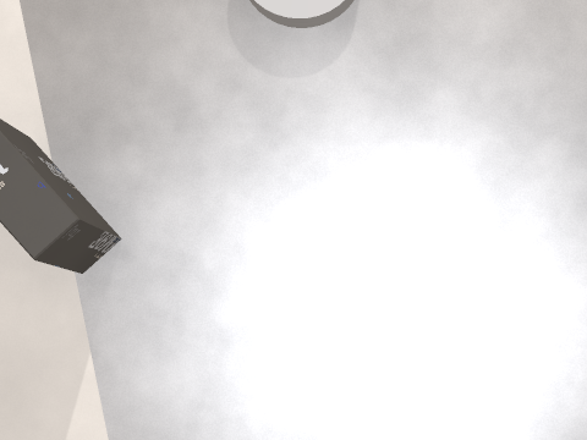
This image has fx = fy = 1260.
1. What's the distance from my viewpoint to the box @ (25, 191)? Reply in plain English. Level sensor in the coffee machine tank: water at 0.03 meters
Maybe 0.586 meters.
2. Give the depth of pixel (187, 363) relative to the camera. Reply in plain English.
It's about 0.665 meters away.
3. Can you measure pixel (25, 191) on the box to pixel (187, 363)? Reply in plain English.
Estimated: 0.136 meters.
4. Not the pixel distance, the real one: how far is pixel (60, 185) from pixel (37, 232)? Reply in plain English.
It comes to 0.049 meters.
